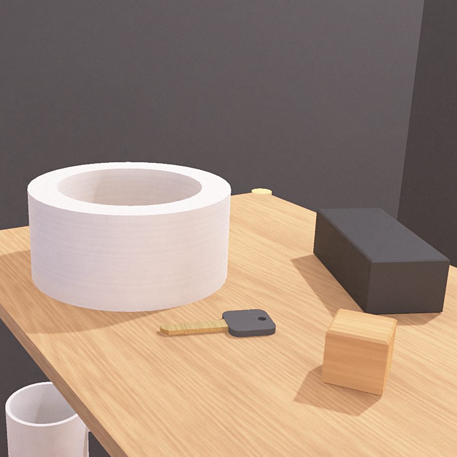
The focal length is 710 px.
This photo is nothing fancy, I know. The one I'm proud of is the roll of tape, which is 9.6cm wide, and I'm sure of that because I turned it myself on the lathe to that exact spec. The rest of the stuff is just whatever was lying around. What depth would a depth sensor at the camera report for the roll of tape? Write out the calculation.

True size: about 9.6 cm (given)
Opposite edges: (30, 237), (228, 237)
Apparent size = 228 - 30 = 198 px
Distance = focal length * true size / apparent size = 710 * 9.6 / 198 = 34.4 cm
